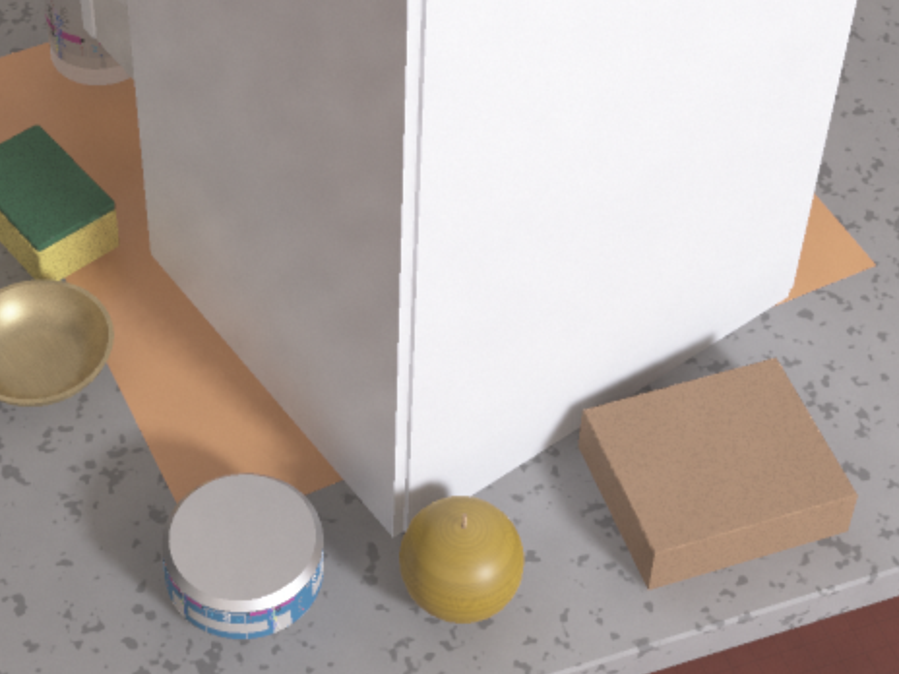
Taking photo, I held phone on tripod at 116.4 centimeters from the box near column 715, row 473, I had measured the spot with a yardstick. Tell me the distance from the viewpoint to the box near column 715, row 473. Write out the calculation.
Distance from the camera ≈ 116.4 cm (from the question)
There's nothing to calculate: the depth is 116.4 cm.
